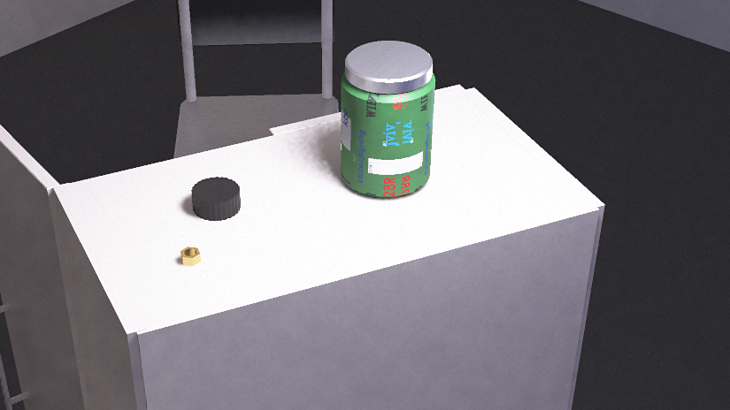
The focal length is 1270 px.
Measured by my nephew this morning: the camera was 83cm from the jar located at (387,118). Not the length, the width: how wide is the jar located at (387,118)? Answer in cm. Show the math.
Distance from the camera: about 83.0 cm (your figure)
Endpoints: (341, 119), (433, 119)
Size in the image = 433 - 341 = 92 px
True size = distance from the camera * size in the image / focal length = 83.0 * 92 / 1270 = 6.0 cm
